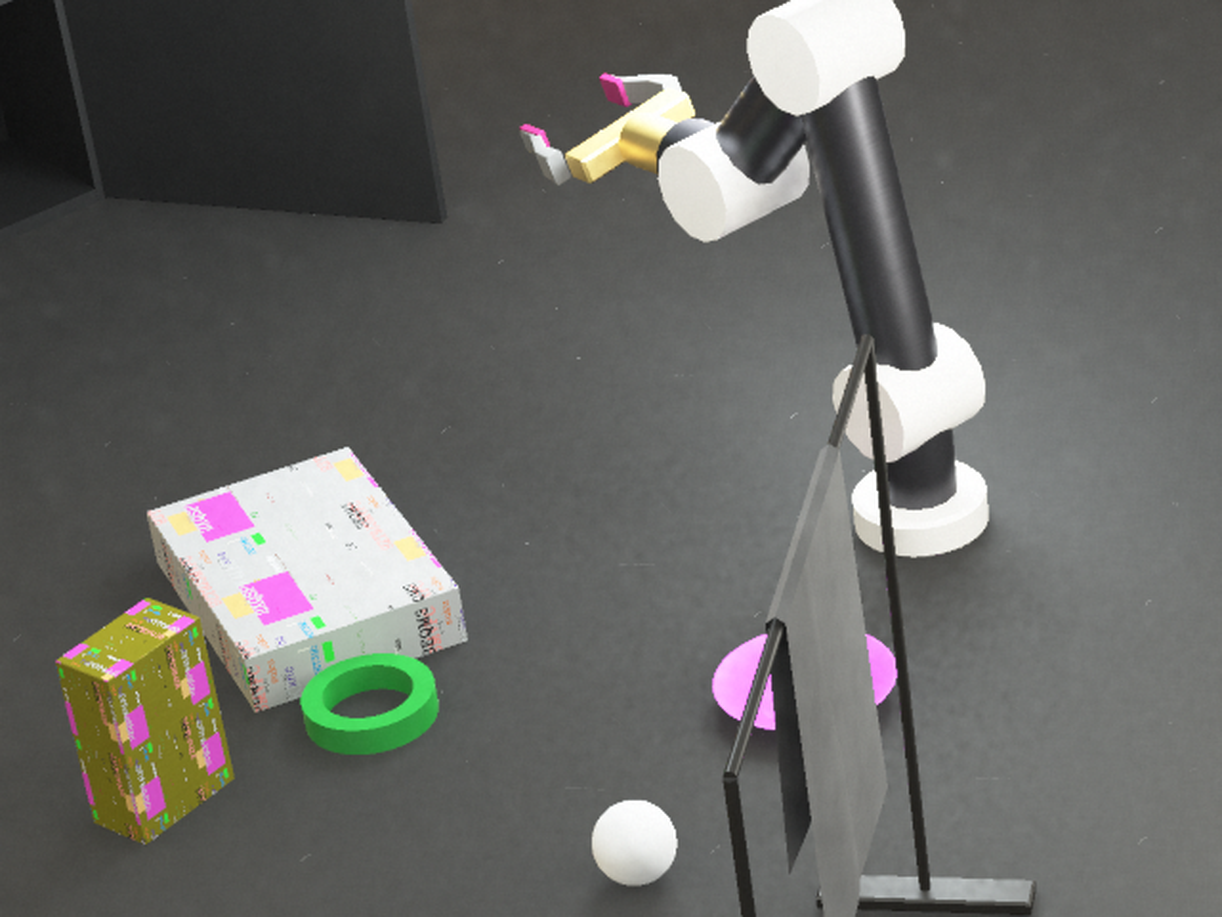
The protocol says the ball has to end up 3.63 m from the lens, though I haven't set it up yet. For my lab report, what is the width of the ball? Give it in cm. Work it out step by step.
Depth ~ 288.7 cm
Opposite edges: (604, 872), (664, 813)
Size in pixels = sqrt((664 - 604)**2 + (872 - 813)**2) = 84 px
Focal length ~ 3850 px
Real size = depth * size in pixels / focal length = 288.7 * 84 / 3850 = 6.3 cm
